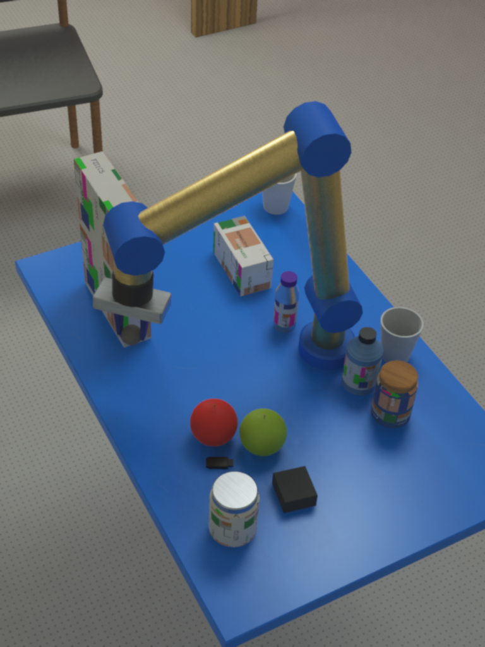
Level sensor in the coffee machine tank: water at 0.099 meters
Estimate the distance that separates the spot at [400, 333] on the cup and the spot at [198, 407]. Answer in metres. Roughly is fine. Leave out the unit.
0.4

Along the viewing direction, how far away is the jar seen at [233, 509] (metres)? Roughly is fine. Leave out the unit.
1.6

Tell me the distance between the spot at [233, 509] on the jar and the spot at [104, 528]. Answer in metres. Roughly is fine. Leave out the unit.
1

